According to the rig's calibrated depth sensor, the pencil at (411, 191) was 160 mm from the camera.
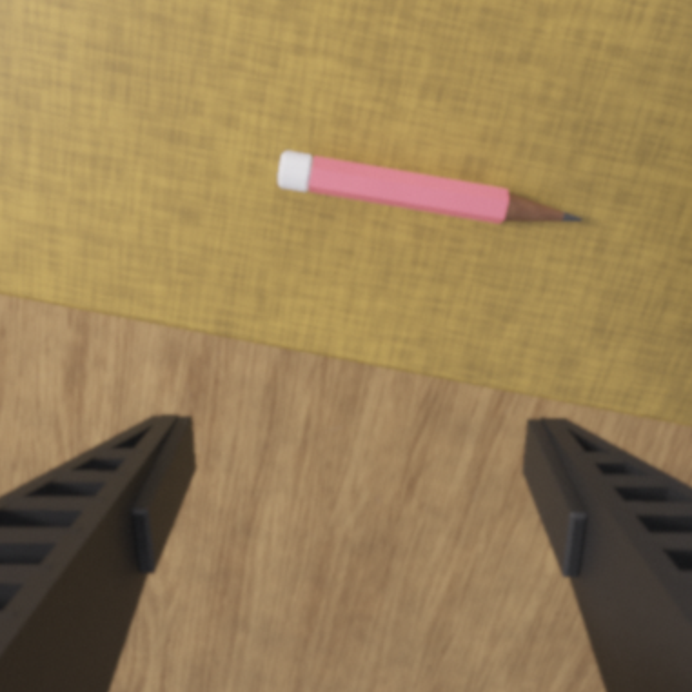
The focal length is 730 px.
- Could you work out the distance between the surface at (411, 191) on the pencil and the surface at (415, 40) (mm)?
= 32
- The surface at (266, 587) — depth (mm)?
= 797
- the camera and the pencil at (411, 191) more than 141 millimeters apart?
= Yes.
